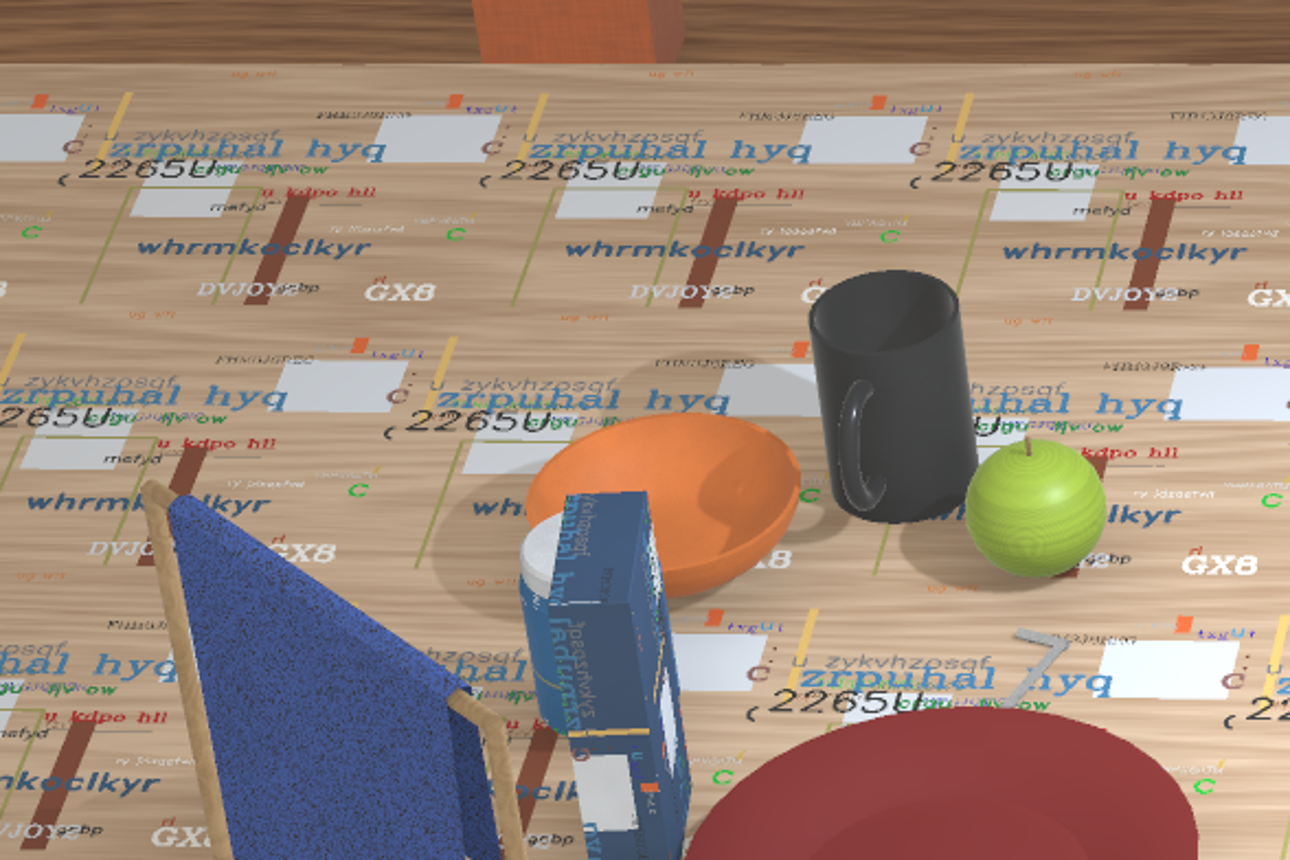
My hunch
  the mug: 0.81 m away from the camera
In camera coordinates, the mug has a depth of 4.17 m.
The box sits 3.92 m from the camera.
